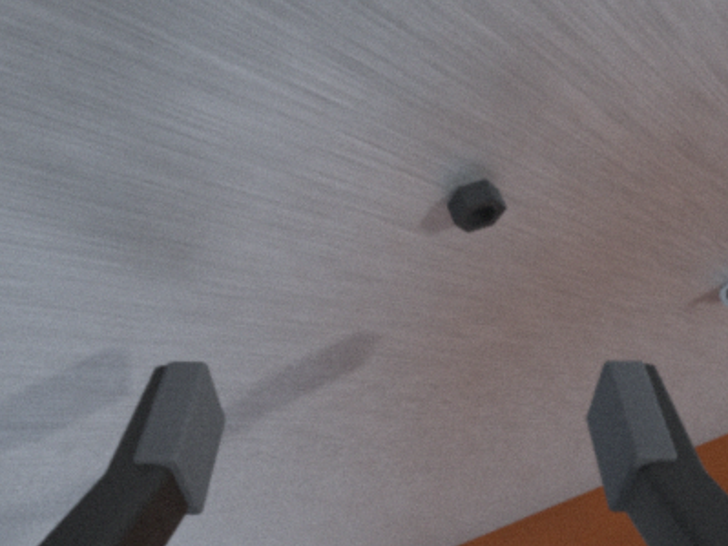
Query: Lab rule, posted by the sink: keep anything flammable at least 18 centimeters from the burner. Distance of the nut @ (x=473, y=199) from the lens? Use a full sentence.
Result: The nut @ (x=473, y=199) has a depth from the camera of 12 centimeters.
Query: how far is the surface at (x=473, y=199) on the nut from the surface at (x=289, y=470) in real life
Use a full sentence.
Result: Between the surface at (x=473, y=199) on the nut and the surface at (x=289, y=470), the distance is 18.1 centimeters.
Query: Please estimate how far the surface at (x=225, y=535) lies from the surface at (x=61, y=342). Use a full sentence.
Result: A straight line from the surface at (x=225, y=535) to the surface at (x=61, y=342) would be 24.4 centimeters long.
